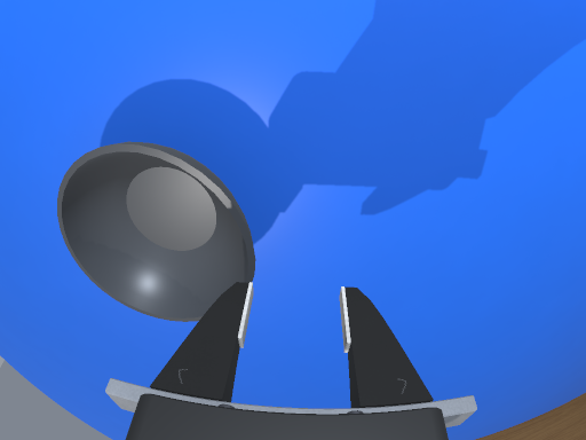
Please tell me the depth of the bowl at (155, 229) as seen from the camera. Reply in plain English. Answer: The bowl at (155, 229) sits about 155 millimeters away.
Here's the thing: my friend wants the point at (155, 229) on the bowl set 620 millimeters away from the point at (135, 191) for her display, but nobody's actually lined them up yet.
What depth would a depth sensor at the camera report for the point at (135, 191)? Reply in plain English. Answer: It's 142 millimeters away.
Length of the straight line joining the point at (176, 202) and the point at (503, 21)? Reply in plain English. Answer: 179 millimeters
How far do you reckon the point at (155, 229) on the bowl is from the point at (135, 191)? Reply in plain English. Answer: Just about 24 millimeters.
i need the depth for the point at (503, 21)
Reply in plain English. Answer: The point at (503, 21) sits about 92 millimeters away.
